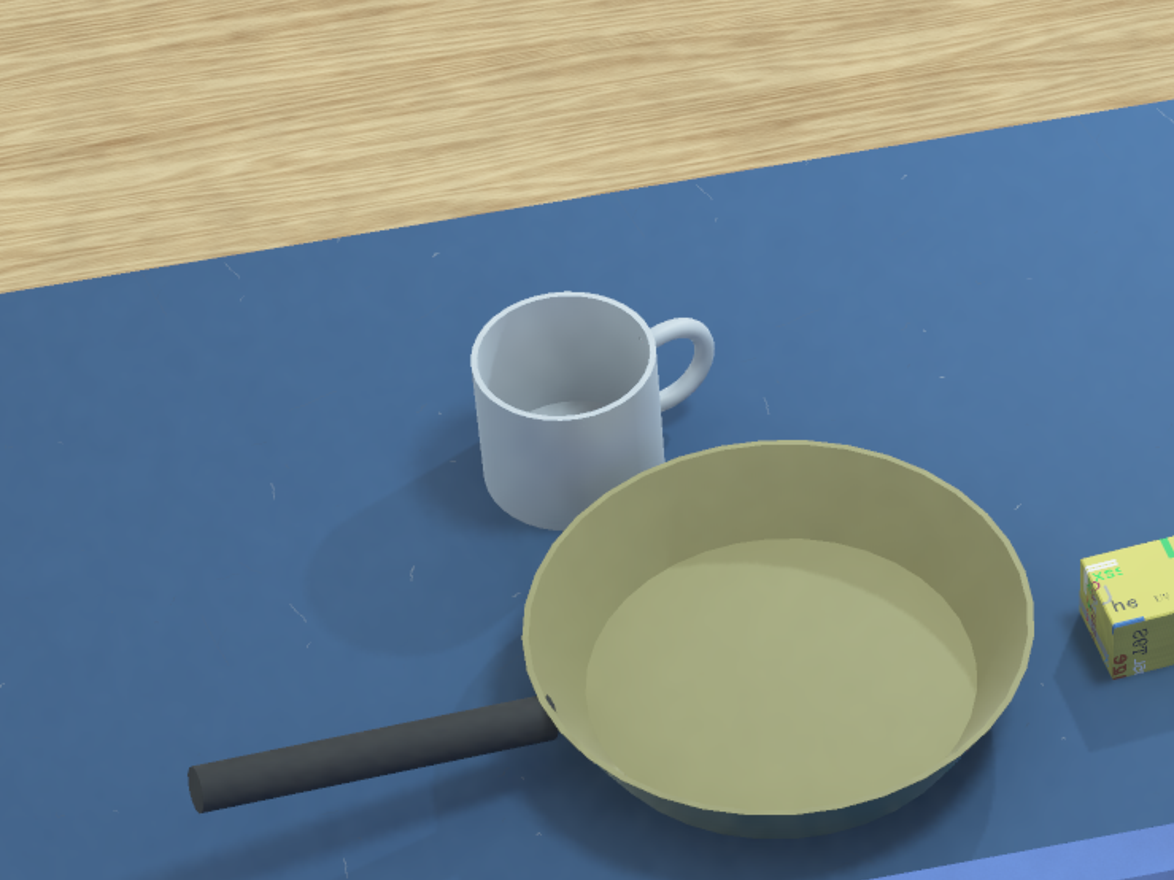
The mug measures 0.1 m across.
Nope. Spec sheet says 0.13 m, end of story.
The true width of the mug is 0.13 m.
